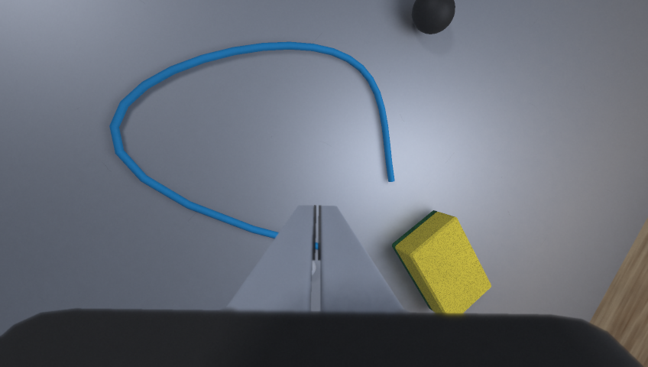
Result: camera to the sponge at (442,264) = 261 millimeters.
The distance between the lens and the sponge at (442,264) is 261 millimeters.
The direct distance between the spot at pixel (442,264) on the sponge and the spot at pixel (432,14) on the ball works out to 180 millimeters.
